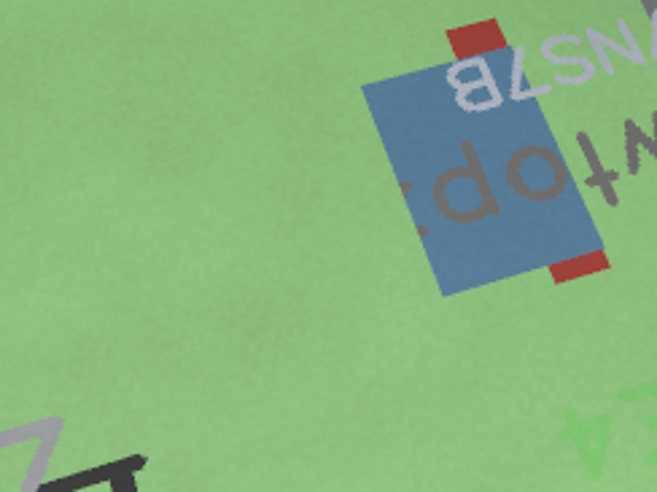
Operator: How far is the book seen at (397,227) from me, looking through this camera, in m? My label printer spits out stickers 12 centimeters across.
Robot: 0.131 m, roughly.
